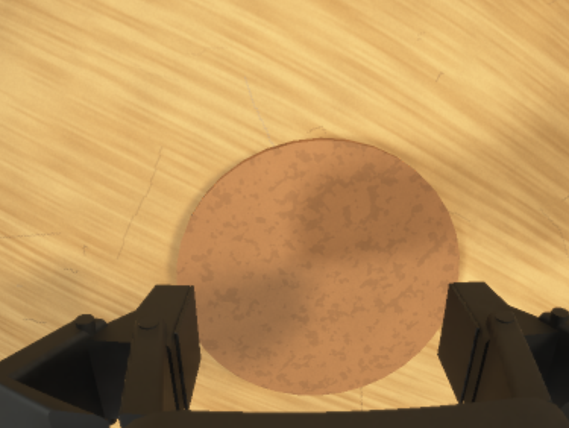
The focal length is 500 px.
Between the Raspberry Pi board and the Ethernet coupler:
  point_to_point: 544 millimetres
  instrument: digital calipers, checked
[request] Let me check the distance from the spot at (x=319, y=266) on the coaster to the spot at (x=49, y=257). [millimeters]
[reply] 100 millimetres
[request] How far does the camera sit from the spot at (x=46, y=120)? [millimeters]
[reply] 157 millimetres
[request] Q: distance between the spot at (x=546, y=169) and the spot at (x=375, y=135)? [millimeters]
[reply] 68 millimetres
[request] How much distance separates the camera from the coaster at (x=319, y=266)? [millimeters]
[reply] 174 millimetres
